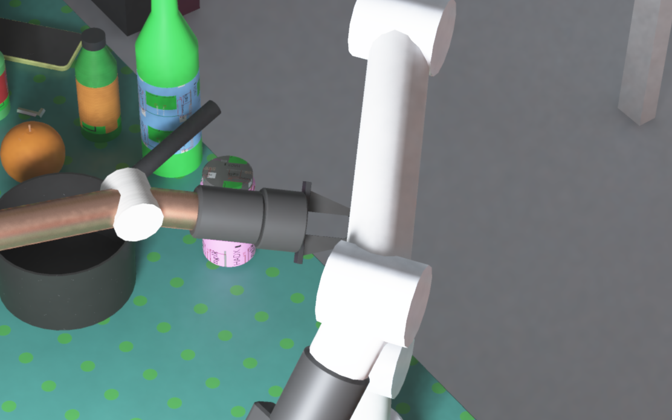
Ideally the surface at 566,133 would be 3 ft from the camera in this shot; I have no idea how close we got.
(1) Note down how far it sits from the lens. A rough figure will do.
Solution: Estimated at 13 ft.
